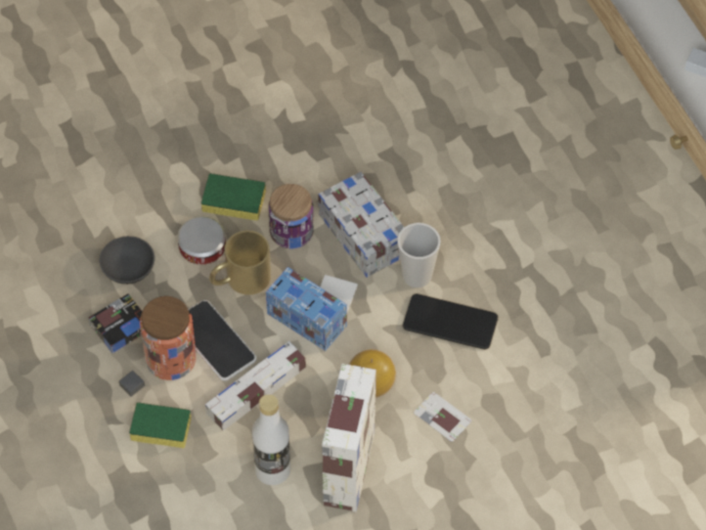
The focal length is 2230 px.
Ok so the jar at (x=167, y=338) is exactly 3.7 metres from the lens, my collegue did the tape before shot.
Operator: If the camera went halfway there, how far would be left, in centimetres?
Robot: 185
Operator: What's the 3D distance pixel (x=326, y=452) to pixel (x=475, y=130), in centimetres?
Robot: 83
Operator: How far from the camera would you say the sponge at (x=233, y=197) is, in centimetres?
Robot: 399
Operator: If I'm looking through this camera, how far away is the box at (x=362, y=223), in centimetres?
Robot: 391
